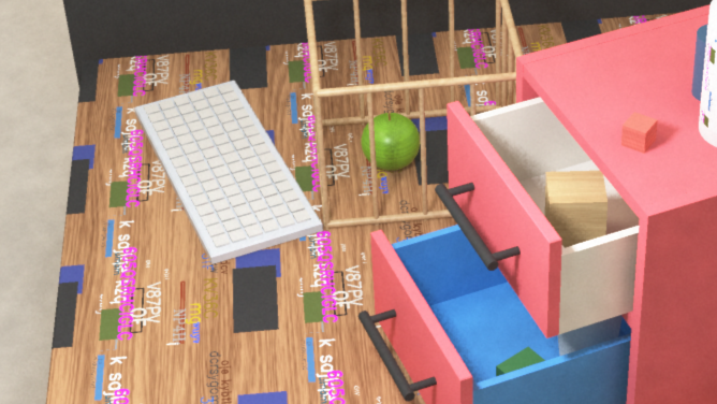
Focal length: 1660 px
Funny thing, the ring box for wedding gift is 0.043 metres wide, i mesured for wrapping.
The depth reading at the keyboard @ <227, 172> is 1.9 metres.
